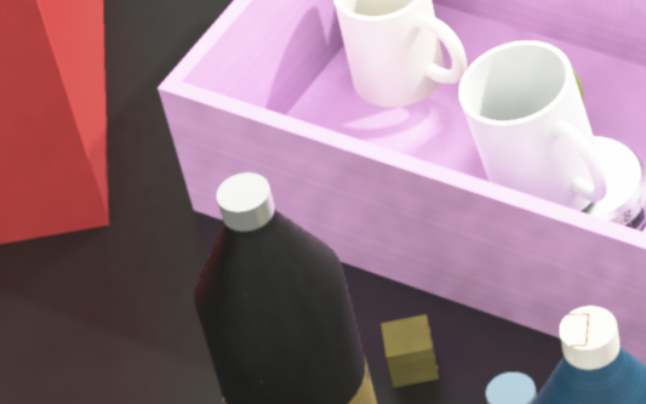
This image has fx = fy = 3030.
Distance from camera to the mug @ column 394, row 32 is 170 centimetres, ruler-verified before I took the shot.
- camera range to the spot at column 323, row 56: 177 centimetres
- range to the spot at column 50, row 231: 172 centimetres
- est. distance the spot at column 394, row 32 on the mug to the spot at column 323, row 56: 8 centimetres
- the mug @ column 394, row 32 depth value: 170 centimetres
